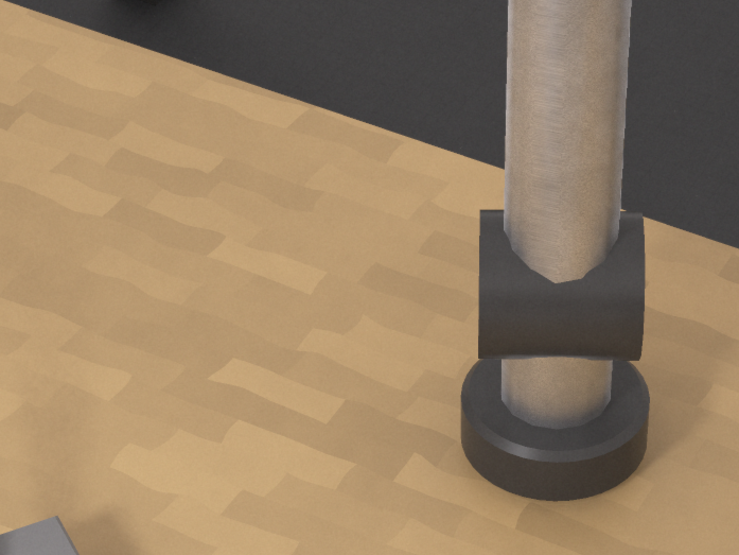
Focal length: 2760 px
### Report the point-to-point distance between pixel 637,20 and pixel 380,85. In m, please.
0.31 m

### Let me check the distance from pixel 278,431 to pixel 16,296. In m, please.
0.19 m

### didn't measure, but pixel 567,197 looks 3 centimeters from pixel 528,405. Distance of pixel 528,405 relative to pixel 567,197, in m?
0.13 m

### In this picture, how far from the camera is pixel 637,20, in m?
3.06 m

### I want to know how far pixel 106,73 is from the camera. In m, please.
1.69 m

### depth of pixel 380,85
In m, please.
2.97 m

